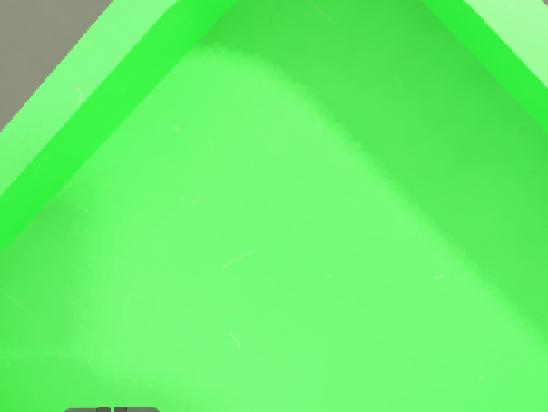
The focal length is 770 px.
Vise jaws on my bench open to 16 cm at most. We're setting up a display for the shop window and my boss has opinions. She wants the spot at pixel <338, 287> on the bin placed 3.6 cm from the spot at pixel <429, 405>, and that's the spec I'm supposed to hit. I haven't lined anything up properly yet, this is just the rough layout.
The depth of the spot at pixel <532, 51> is 12.8 cm.
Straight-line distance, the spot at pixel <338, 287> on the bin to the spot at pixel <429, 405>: 4.4 cm.
